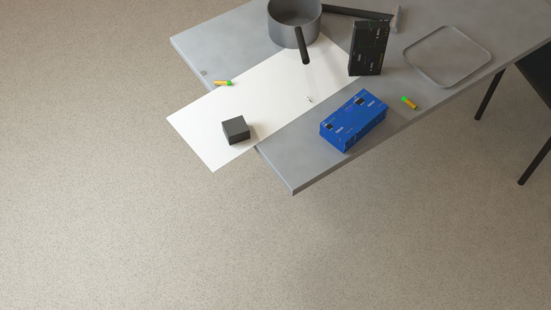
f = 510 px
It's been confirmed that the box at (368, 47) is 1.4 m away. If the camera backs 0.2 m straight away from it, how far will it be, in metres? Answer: 1.6 m
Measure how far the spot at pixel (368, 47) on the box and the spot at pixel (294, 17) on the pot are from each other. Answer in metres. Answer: 0.3 m
